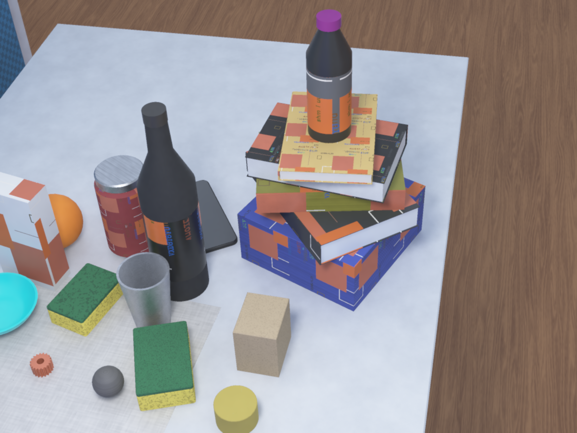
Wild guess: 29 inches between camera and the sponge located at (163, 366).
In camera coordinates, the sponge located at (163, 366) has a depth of 44 inches.
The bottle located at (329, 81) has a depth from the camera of 43 inches.
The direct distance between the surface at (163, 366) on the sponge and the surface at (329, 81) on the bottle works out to 16 inches.
